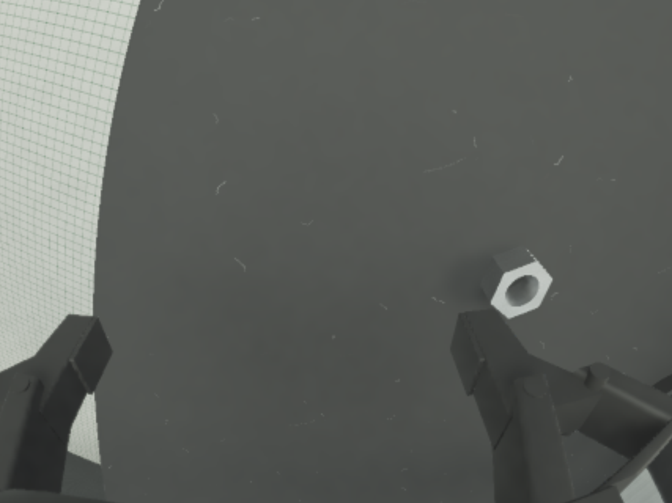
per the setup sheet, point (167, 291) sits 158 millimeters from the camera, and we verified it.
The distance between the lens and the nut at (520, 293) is 159 millimeters.
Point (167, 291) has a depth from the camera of 158 millimeters.
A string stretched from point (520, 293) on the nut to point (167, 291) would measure 148 millimeters.
